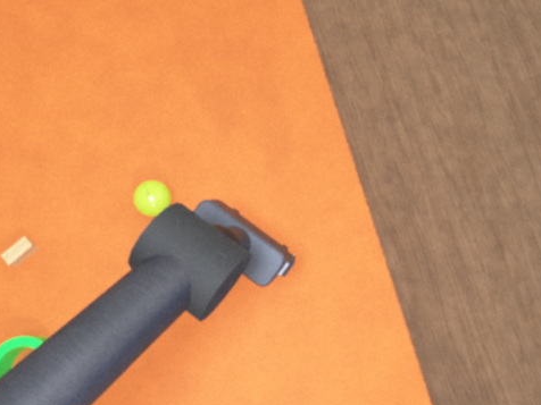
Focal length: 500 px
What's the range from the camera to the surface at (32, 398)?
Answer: 302 mm
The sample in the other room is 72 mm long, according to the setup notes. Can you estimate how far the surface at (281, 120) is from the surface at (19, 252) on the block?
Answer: 507 mm
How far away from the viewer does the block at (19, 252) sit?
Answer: 841 mm
